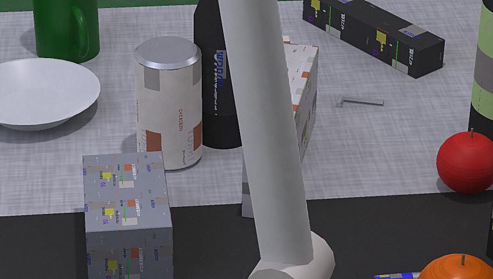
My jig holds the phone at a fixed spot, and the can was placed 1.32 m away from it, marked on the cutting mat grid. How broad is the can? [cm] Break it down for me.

Distance from the camera = 132.0 cm, as given
Endpoints: (135, 103), (201, 103)
Apparent size = 201 - 135 = 66 px
Focal length ≈ 1370 px
Physical size = distance from the camera × apparent size / focal length = 132.0 × 66 / 1370 = 6.4 cm
